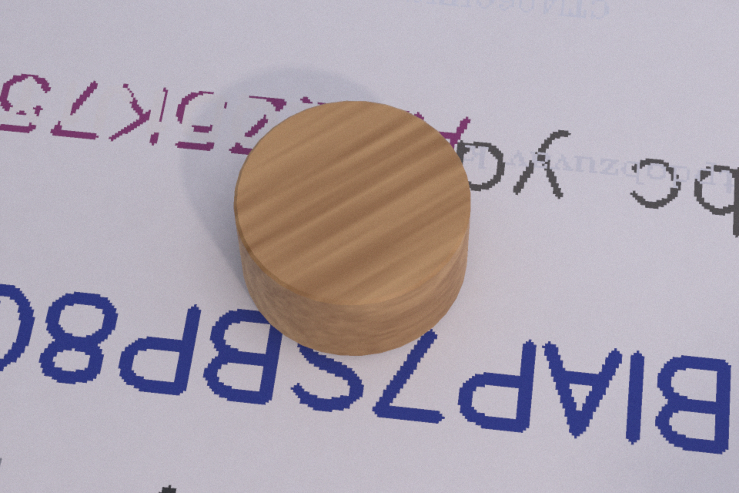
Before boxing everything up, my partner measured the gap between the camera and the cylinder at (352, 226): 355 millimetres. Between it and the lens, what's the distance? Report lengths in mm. 355 millimetres
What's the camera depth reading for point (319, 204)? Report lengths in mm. Around 357 millimetres
